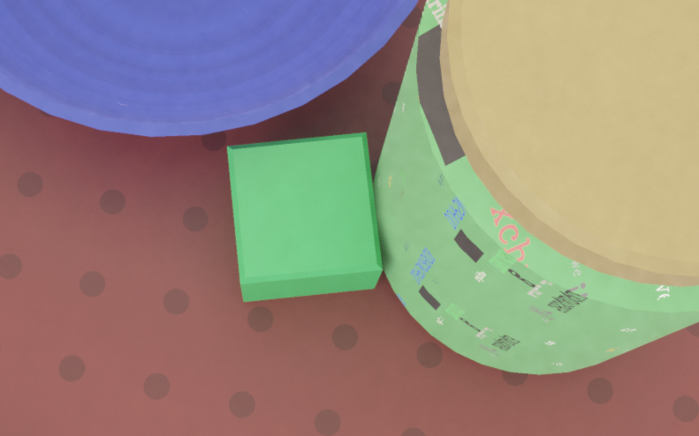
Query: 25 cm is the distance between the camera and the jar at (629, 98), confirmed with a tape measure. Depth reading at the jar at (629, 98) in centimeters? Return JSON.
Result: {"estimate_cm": 25}
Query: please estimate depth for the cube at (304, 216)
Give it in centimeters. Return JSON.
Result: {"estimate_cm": 37.3}
